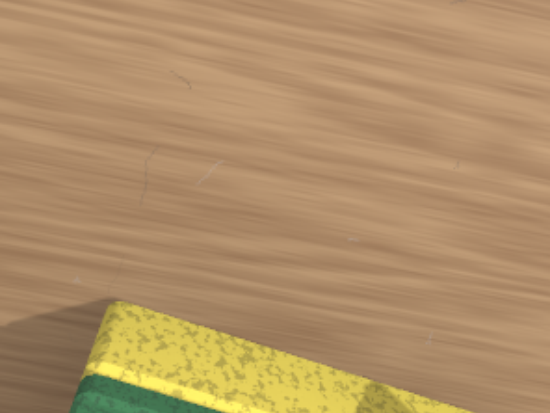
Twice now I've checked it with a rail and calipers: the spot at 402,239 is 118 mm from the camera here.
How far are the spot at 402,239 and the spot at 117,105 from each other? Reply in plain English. Taking depth into account, the spot at 402,239 and the spot at 117,105 are 49 mm apart.
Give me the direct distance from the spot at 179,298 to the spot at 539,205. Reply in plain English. Going straight from the spot at 179,298 to the spot at 539,205 covers 59 mm.
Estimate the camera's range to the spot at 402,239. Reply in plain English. Seen from the camera, the spot at 402,239 lies at a depth of 118 mm.
